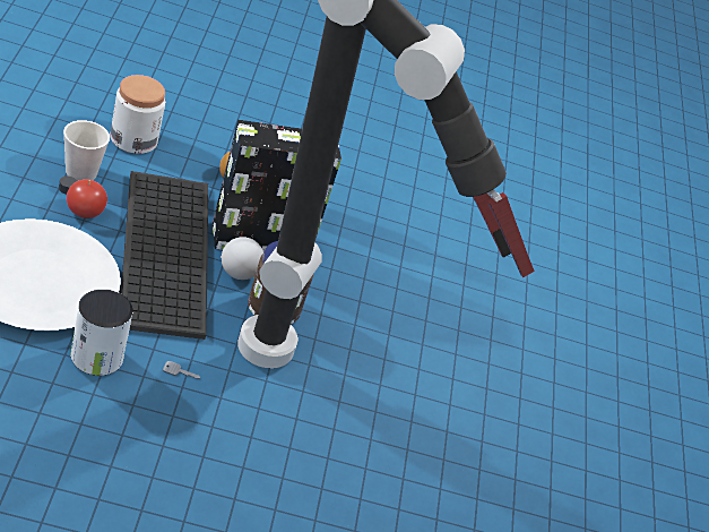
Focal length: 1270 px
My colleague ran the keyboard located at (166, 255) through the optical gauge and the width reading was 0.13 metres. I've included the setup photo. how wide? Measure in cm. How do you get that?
Actual span: about 13.0 cm (given)
No estimate is needed, so the answer is 13.0 cm.
